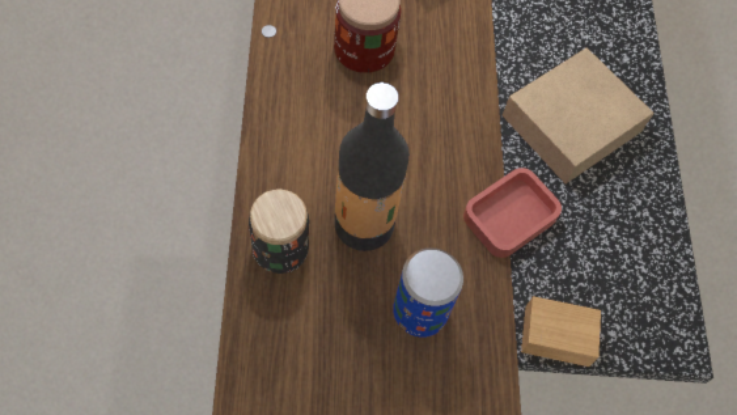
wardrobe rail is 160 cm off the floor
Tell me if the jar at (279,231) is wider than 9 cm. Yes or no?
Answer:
no
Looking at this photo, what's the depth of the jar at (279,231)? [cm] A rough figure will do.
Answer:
around 99 cm
